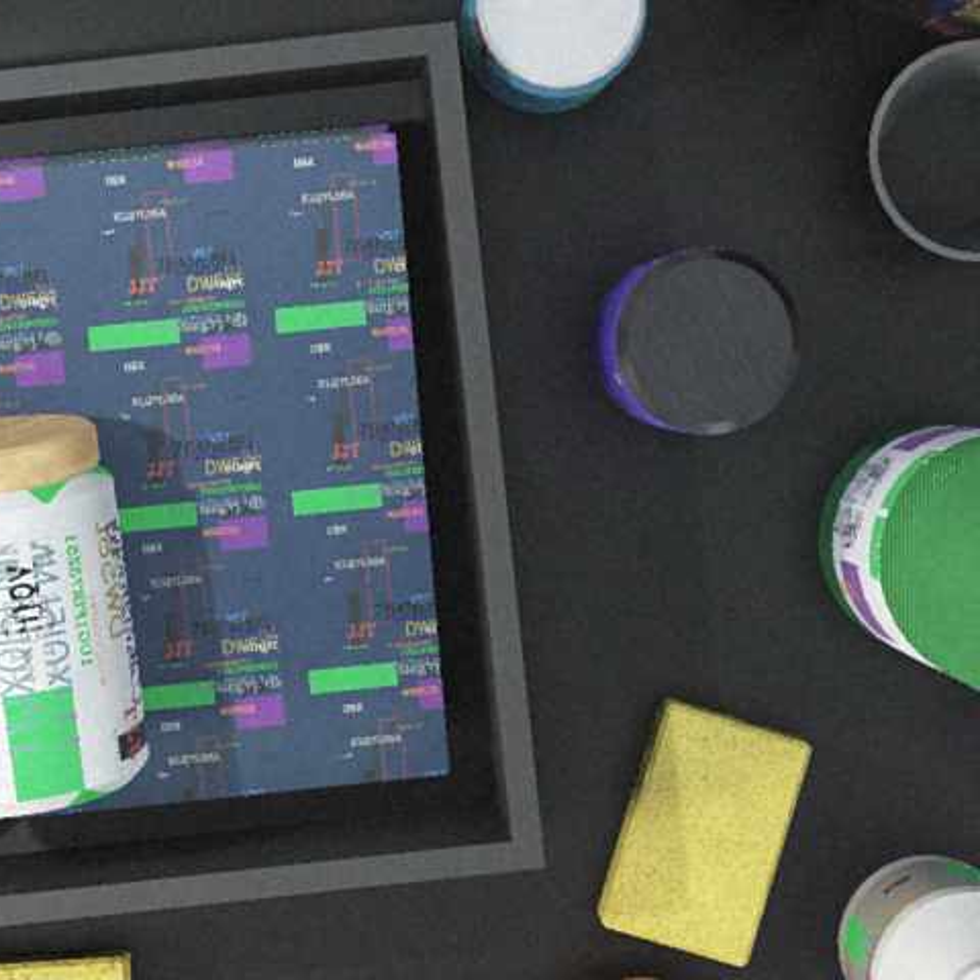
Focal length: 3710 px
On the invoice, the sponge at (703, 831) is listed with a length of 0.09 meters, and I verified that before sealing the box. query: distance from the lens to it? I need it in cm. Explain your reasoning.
Actual size: about 9.0 cm, as given
Opposite edges: (669, 943), (736, 718)
Size in the image = sqrt((736 - 669)^2 + (943 - 718)^2) = 235 px
Depth = focal length * actual size / size in the image = 3710 * 9.0 / 235 = 142.1 cm
